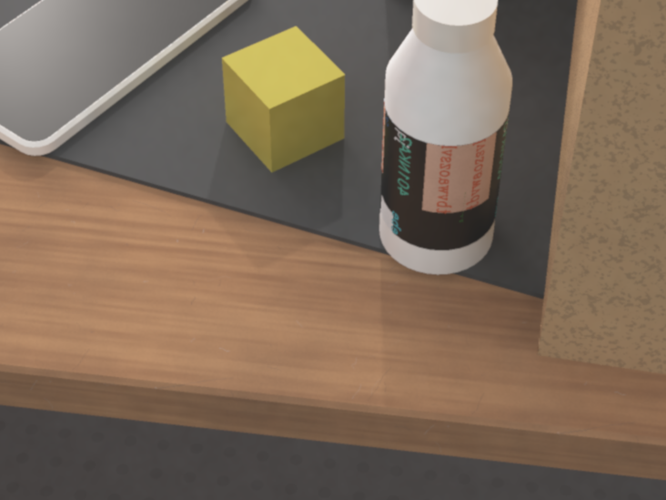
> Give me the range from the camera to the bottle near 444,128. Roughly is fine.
about 53 centimetres
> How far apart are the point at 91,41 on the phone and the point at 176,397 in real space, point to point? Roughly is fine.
about 20 centimetres
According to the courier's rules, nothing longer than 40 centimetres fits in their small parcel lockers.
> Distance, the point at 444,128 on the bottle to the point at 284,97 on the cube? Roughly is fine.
about 10 centimetres
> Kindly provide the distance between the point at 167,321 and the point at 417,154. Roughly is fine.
about 12 centimetres
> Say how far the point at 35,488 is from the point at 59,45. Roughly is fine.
about 83 centimetres
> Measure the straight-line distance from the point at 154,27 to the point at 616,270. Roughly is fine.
about 27 centimetres
